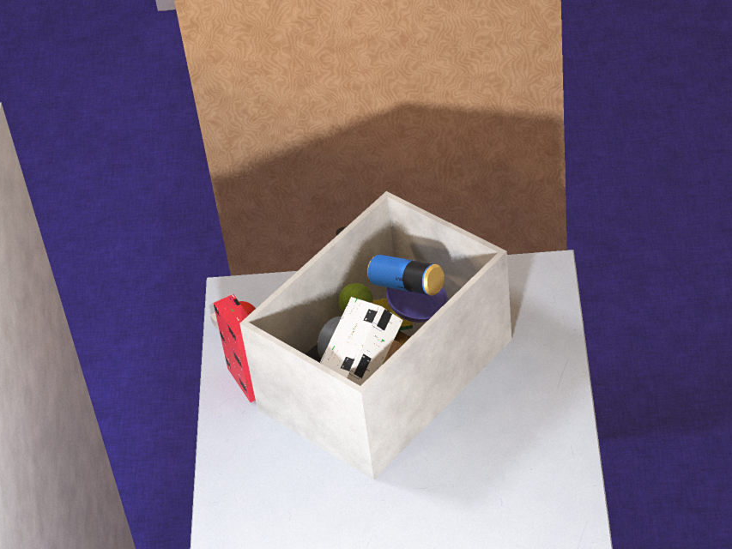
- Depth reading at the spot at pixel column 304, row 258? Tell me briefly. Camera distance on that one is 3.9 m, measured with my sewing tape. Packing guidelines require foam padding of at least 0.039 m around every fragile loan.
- The camera sees the spot at pixel column 304, row 258 at a depth of 3.9 m.
